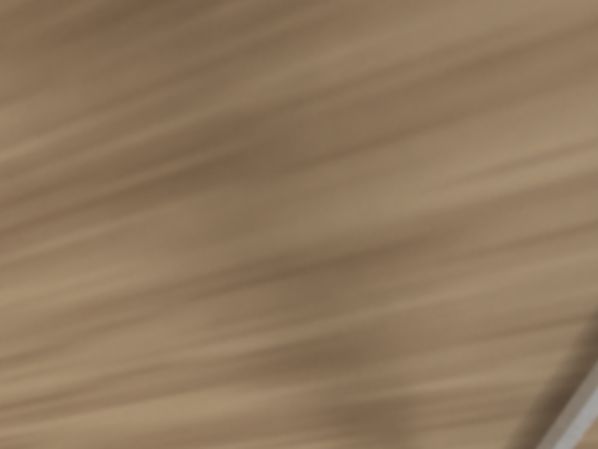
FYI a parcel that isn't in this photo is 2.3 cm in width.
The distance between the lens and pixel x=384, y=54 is 7.3 cm.
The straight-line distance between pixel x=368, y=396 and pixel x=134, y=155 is 4.1 cm.
